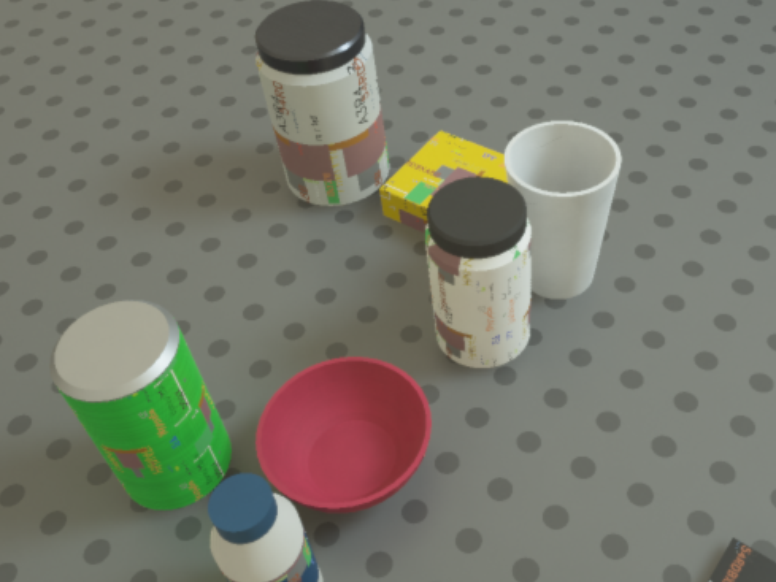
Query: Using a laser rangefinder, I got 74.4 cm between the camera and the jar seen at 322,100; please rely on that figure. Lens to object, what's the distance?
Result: That's given as 74.4 cm.
